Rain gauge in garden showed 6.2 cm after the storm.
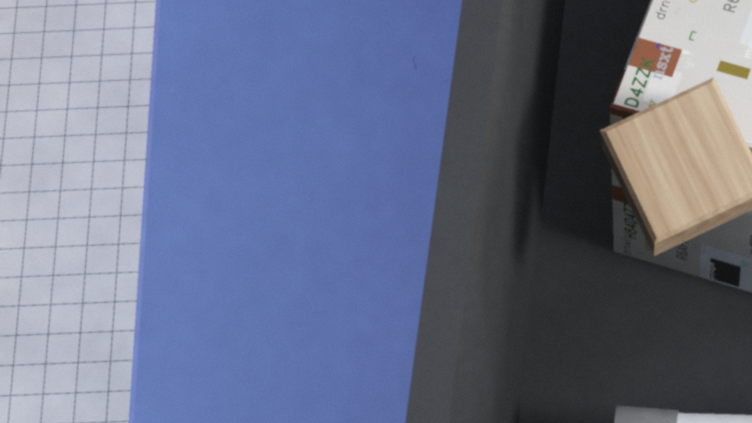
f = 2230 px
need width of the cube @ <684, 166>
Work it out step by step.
Distance ≈ 56.5 cm
Edges: (625, 194), (744, 138)
Size in pixels = sqrt((744 - 625)^2 + (194 - 138)^2) = 132 px
Physical size = distance * size in pixels / focal length = 56.5 * 132 / 2230 = 3.3 cm
